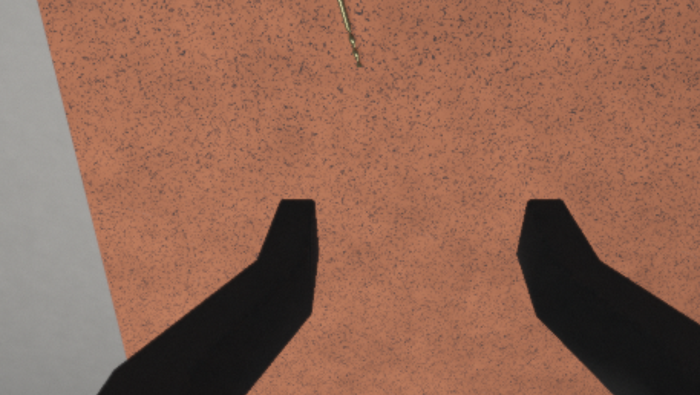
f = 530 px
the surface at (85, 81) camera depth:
43.4 cm.
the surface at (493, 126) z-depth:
45.2 cm.
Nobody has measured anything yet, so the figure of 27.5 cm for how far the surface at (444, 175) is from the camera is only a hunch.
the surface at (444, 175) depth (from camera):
48.6 cm.
